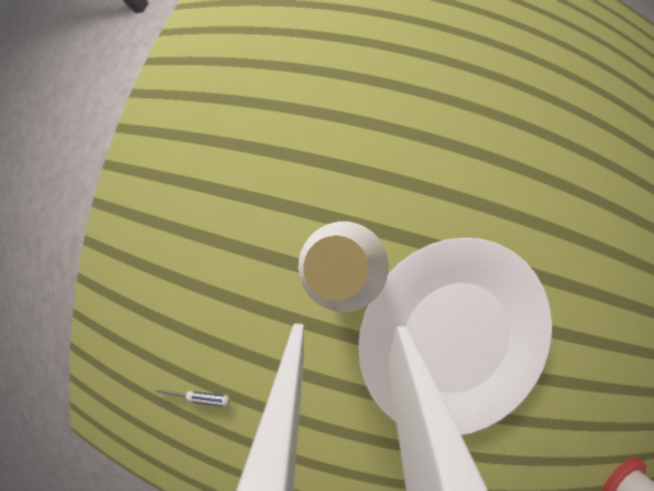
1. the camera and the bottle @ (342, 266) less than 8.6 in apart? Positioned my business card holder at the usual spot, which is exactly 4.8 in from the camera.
Yes.
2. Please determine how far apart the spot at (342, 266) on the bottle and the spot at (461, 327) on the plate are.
Estimated: 8.5 in.
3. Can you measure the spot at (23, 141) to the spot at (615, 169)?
~94.7 in
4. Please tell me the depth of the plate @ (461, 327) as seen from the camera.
The camera is 11.8 in from the plate @ (461, 327).
